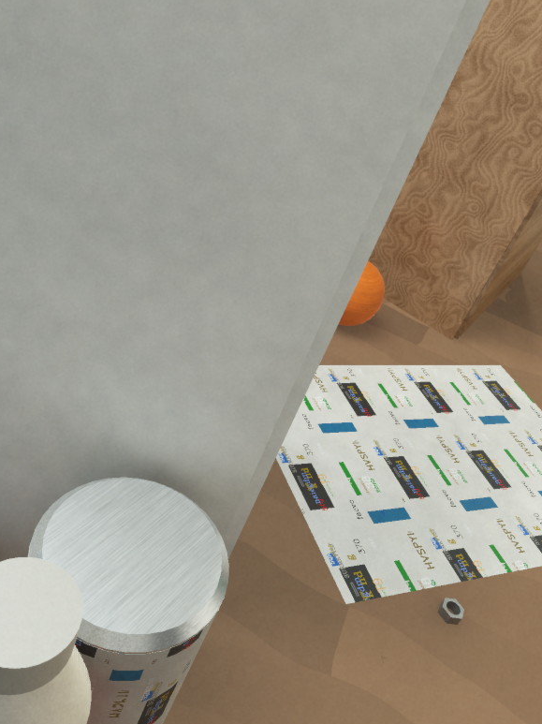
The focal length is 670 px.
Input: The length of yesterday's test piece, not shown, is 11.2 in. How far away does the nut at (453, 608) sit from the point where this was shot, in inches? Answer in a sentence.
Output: In camera coordinates, the nut at (453, 608) has a depth of 16.4 in.
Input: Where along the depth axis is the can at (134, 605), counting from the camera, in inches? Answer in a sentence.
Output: The camera depth at the can at (134, 605) is 9.1 in.
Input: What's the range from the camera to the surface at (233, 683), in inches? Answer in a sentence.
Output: The camera depth at the surface at (233, 683) is 13.3 in.
